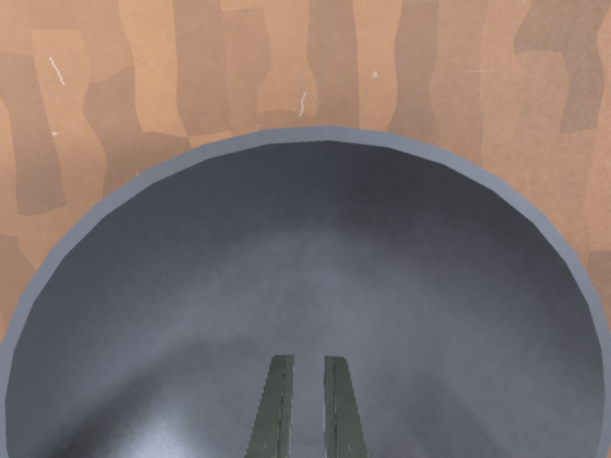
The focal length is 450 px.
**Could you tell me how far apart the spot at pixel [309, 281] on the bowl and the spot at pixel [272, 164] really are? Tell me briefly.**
Just about 4.8cm.

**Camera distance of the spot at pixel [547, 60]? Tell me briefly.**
13.4cm.

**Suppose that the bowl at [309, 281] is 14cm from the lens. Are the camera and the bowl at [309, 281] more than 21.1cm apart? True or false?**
false

